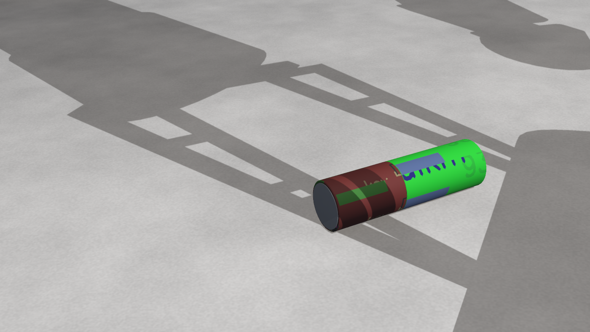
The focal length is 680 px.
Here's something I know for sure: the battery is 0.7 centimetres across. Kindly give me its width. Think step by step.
Real size: about 0.7 cm (given)
So the width is 0.7 cm.
